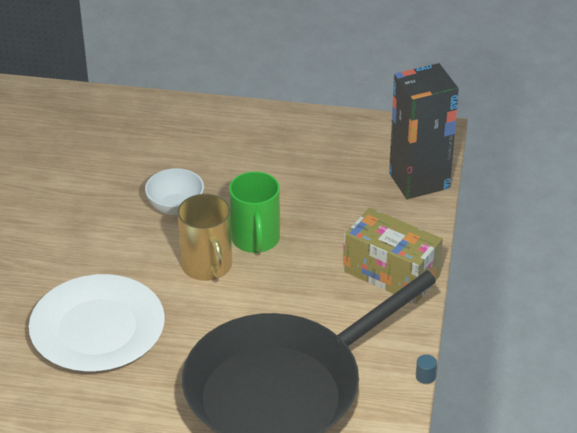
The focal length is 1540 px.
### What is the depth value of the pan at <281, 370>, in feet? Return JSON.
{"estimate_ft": 7}

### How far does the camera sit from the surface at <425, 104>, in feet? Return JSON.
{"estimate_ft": 7.6}

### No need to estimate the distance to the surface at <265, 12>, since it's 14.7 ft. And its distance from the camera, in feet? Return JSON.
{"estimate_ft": 14.7}

